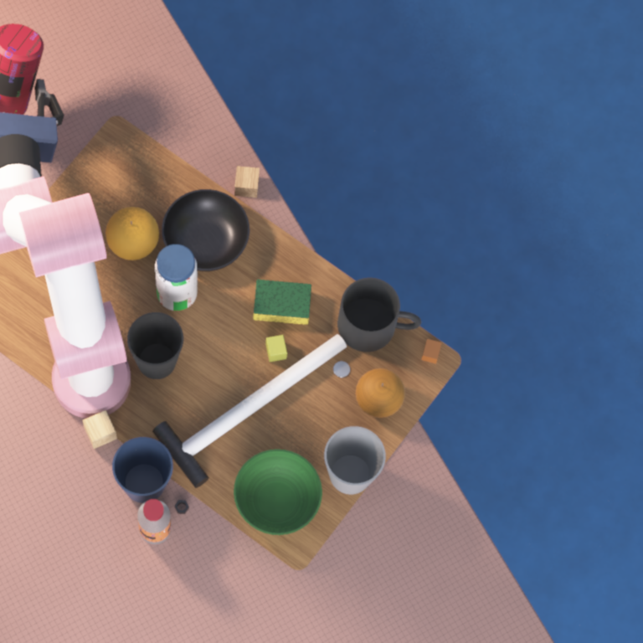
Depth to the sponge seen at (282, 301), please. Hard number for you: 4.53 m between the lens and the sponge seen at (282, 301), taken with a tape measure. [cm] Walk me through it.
Distance = 453.0 cm (given)
Answer: 453.0 cm
